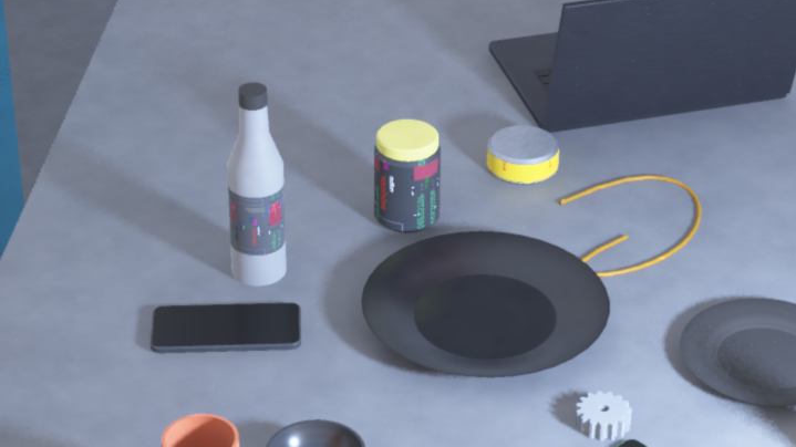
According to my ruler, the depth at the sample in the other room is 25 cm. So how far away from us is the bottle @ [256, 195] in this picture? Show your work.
Actual size ≈ 5.8 cm
Endpoints: (229, 184), (283, 182)
Size in pixels = √((283 − 229)² + (184 − 182)²) = 54 px
Focal length ≈ 2140 px
Distance = focal length × actual size / size in pixels = 2140 × 5.8 / 54 = 229.9 cm
